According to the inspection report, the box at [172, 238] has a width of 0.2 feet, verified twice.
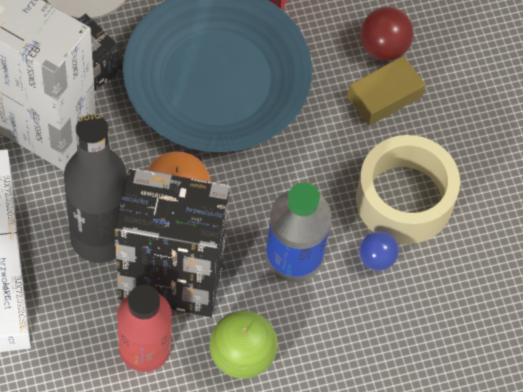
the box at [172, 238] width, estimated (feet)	0.2
